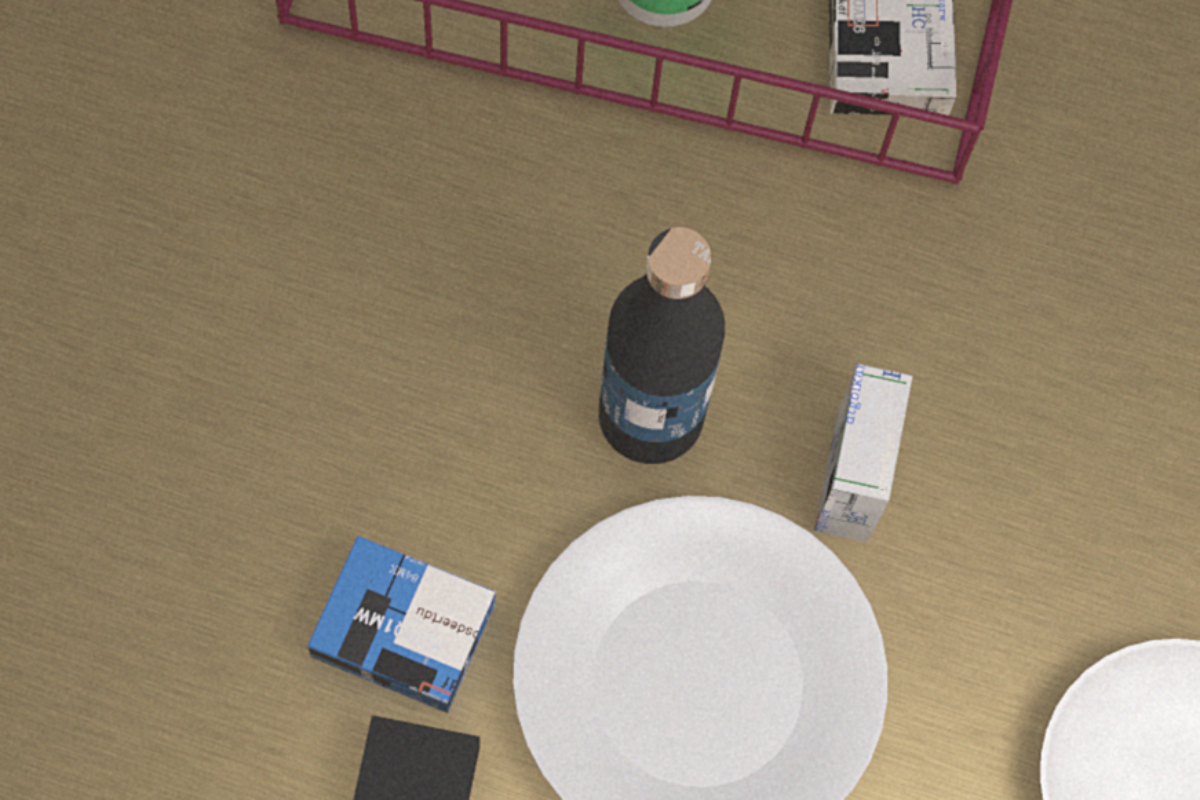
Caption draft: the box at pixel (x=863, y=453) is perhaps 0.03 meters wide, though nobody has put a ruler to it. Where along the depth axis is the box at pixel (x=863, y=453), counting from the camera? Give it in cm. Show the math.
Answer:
Physical span ≈ 3.5 cm
Edges: (831, 447), (896, 460)
Apparent span = √((896 − 831)² + (460 − 447)²) = 66 px
Focal length ≈ 2500 px
Distance = focal length × physical span ÷ apparent span = 2500 × 3.5 ÷ 66 = 132.6 cm
